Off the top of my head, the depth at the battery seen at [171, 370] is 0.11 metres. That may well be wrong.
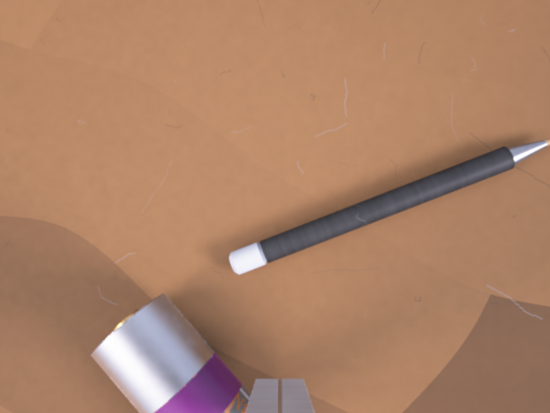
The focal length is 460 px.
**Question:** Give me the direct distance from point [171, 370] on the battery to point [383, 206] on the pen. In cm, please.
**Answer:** 7.6cm

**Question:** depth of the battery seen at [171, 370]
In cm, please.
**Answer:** 12.1cm

